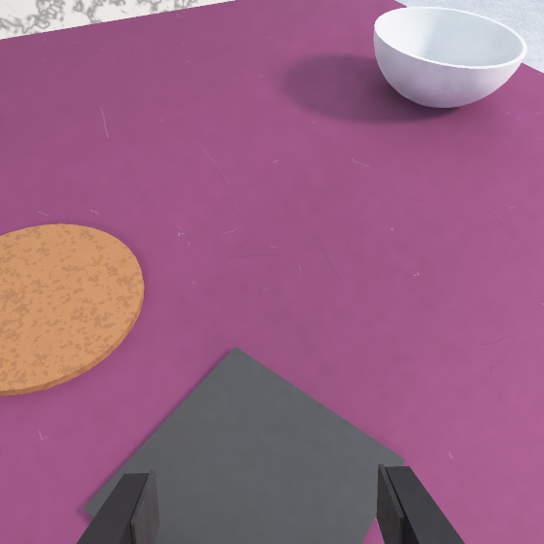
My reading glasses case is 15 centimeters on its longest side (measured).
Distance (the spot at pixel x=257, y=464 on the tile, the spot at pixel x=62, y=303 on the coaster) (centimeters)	11
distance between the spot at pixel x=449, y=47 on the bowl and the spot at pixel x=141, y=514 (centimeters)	39.3
